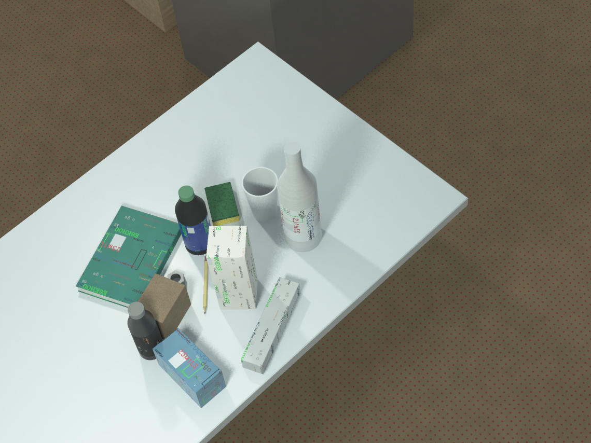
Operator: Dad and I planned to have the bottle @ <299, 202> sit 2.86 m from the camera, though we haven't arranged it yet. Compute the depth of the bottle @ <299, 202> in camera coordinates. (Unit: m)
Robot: 2.14
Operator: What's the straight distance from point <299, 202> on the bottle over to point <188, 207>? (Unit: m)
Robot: 0.22
